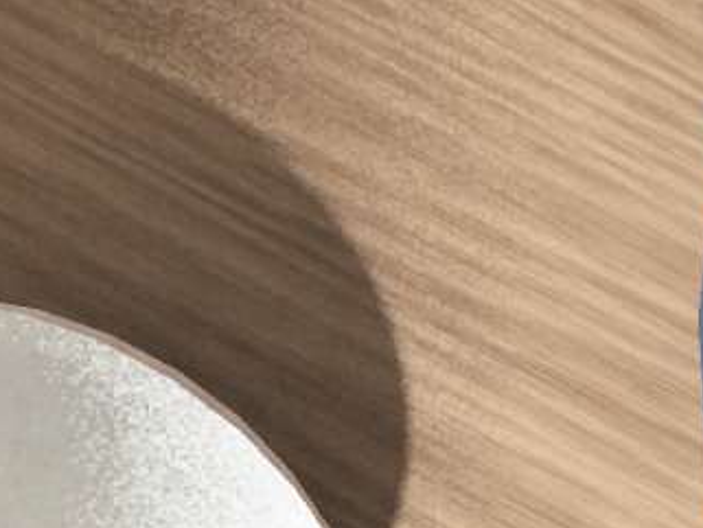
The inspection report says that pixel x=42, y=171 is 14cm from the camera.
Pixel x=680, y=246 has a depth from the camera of 13.3cm.
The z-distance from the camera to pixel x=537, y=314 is 13.8cm.
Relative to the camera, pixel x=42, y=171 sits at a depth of 14cm.
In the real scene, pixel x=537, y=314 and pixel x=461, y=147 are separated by 2.2cm, point to point.
